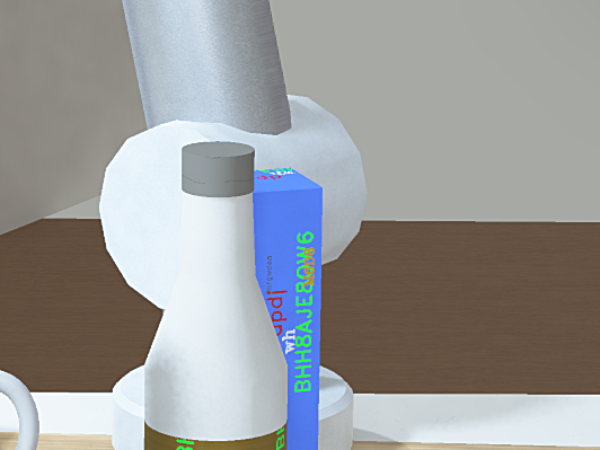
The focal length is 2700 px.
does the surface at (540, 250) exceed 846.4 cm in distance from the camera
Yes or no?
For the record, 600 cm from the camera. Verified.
no
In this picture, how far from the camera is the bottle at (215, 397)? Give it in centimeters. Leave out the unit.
116.9
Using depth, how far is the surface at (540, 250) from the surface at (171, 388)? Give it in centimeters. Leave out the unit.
486.2
